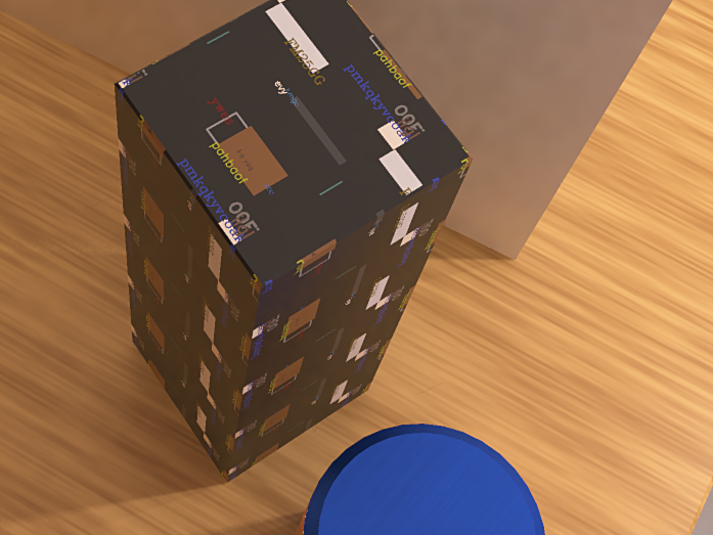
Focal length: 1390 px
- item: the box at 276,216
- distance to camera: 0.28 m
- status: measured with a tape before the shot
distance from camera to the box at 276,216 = 0.28 m
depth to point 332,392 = 0.411 m
